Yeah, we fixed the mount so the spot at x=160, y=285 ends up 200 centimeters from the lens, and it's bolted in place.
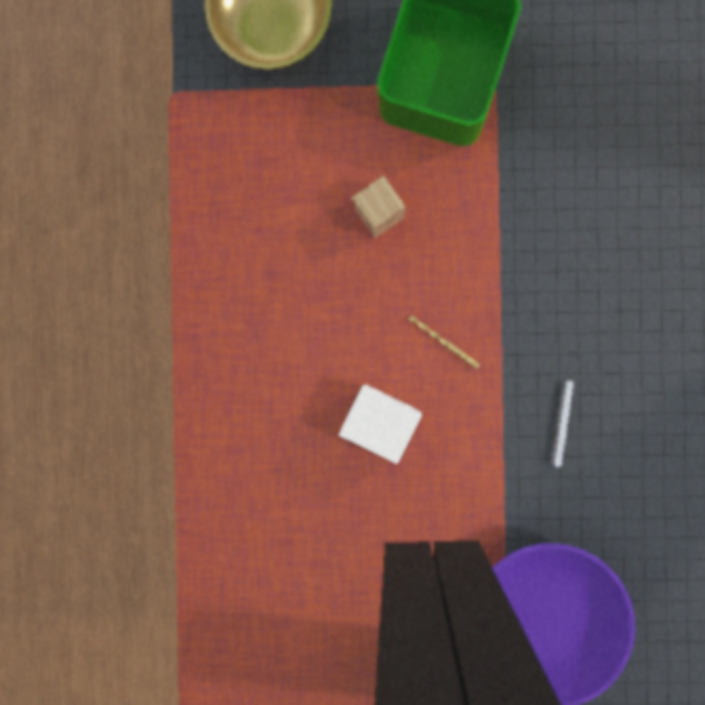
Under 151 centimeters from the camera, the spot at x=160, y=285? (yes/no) no
